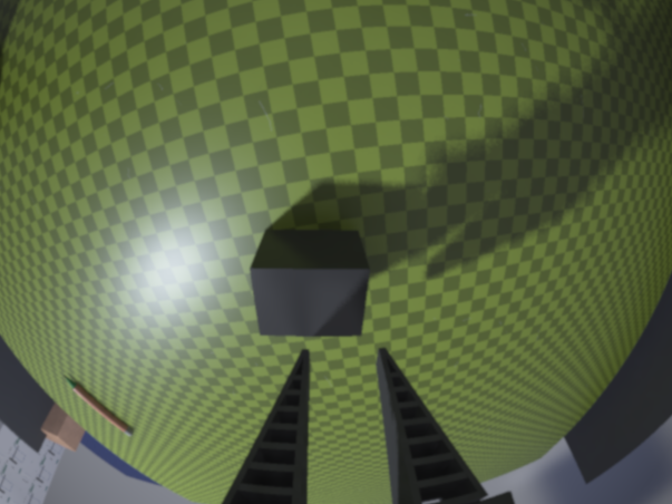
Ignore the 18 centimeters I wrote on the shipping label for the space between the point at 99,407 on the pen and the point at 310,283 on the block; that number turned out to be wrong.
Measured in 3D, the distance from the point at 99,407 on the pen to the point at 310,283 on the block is 32 centimeters.
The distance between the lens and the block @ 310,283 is 10 centimeters.
